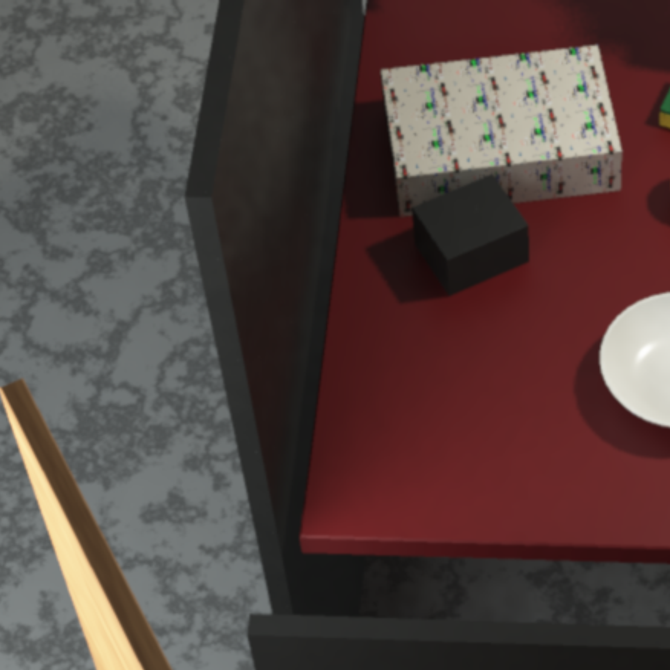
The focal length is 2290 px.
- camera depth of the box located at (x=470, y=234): 2.23m
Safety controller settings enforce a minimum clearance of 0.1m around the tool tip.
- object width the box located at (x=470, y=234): 0.1m
